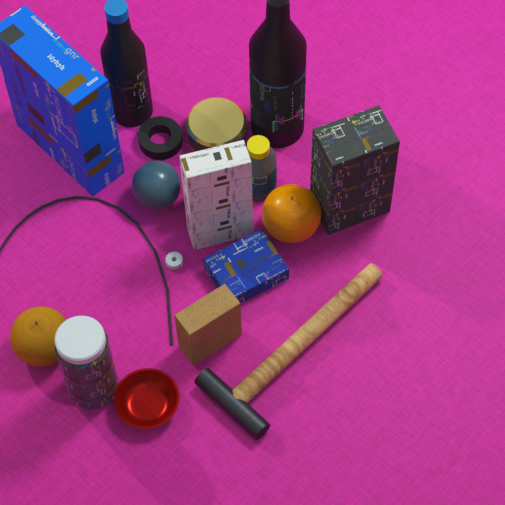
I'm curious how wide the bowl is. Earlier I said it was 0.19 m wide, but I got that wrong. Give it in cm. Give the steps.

Distance ~ 176.8 cm
Opposite edges: (113, 398), (179, 398)
Span in the image = 179 - 113 = 66 px
Focal length ~ 1400 px
Real span = distance * span in the image / focal length = 176.8 * 66 / 1400 = 8.3 cm
